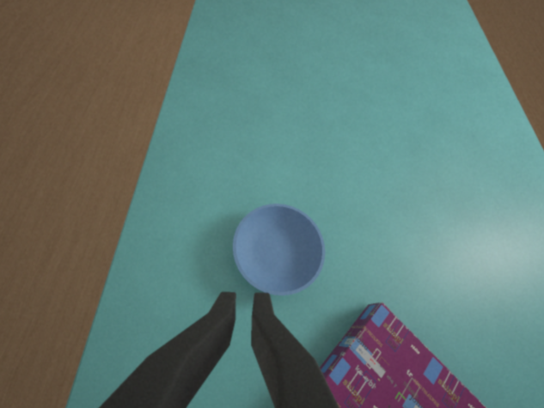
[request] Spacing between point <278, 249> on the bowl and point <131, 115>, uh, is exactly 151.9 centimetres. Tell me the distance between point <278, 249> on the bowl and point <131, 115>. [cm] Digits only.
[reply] 151.9
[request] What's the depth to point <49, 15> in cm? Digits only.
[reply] 167.6
